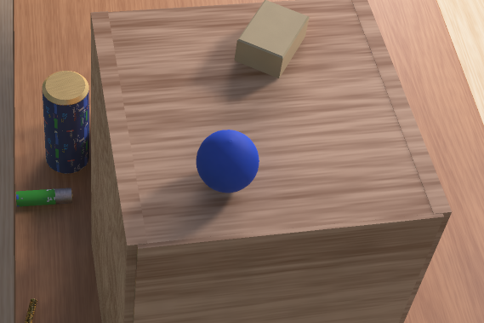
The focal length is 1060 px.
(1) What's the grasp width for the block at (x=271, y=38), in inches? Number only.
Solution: 1.9
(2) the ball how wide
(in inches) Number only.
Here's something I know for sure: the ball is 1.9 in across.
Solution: 1.9
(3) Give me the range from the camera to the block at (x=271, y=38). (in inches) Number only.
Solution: 35.9
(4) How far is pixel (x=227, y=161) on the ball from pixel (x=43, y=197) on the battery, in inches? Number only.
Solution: 19.5
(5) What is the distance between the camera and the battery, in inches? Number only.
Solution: 49
